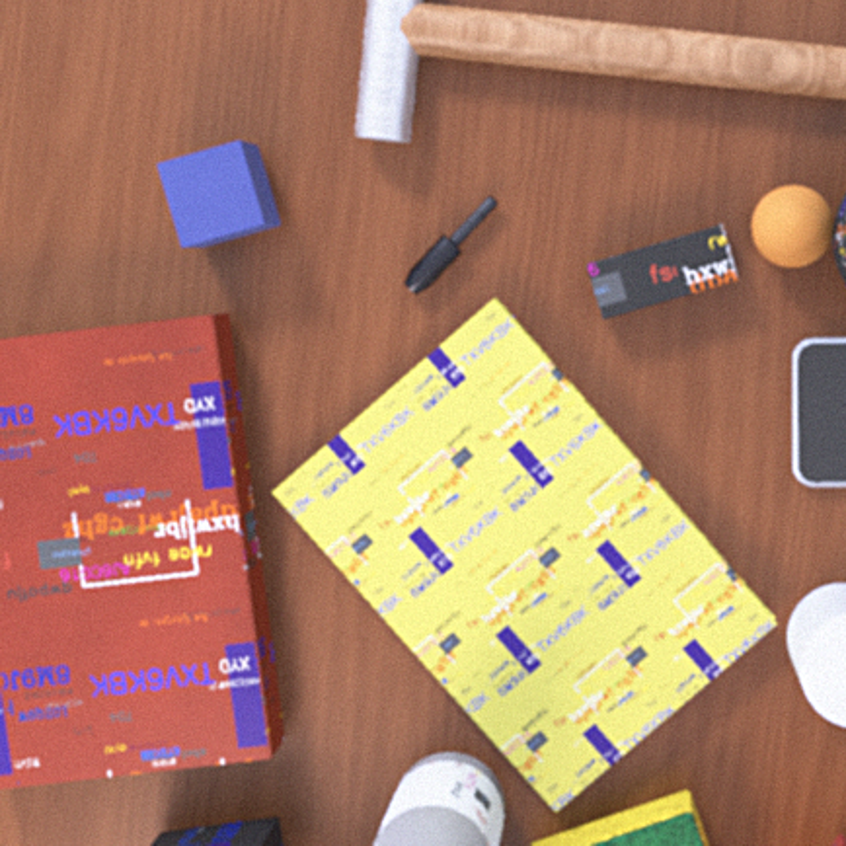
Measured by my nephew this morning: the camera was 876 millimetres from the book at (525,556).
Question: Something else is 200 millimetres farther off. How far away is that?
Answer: That comes to 1076 millimetres.

